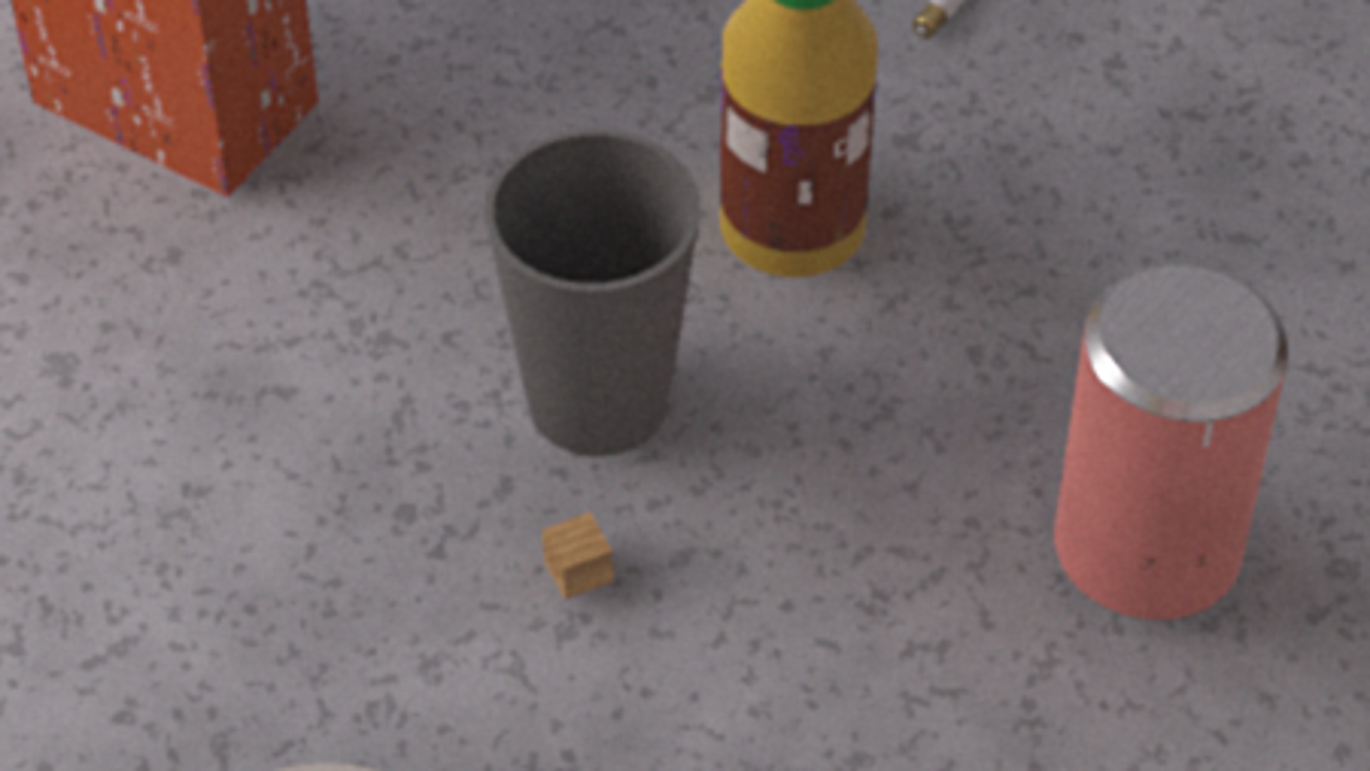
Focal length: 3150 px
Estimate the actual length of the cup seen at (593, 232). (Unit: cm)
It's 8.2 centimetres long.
8.2 centimetres
